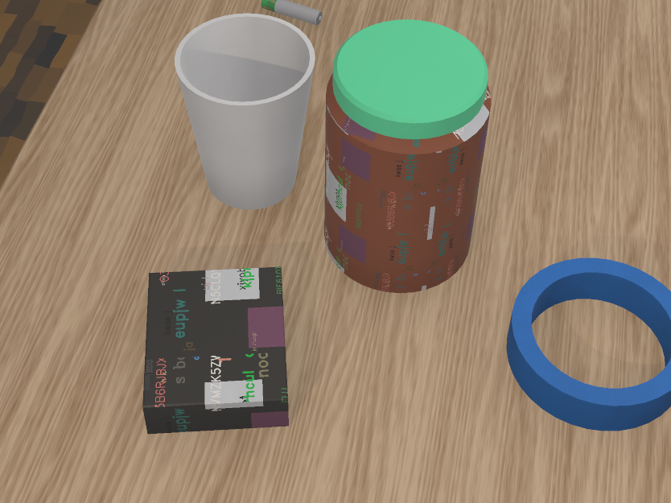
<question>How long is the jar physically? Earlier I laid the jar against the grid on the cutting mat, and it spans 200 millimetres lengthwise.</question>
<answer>200 millimetres</answer>
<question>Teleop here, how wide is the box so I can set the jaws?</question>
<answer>95 millimetres</answer>
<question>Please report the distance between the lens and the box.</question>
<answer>803 millimetres</answer>
